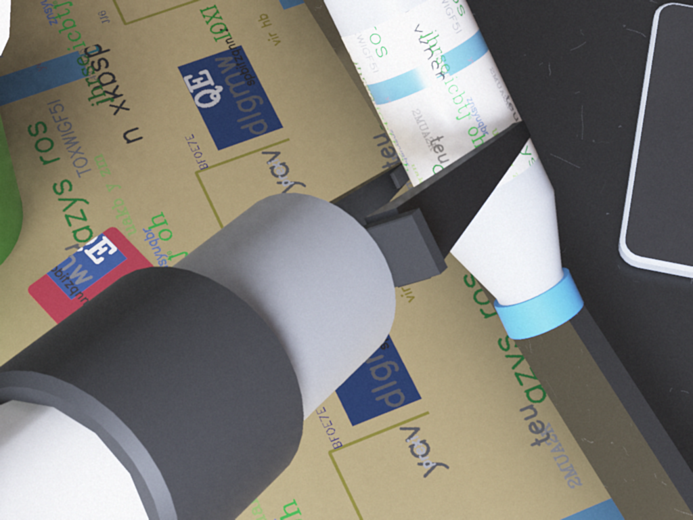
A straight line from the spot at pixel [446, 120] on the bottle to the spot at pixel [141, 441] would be 21.9 cm long.
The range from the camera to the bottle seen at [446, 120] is 62.7 cm.
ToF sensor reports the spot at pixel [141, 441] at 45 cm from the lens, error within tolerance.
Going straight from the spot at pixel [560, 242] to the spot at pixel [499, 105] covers 26.4 cm.
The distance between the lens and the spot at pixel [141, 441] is 45 cm.
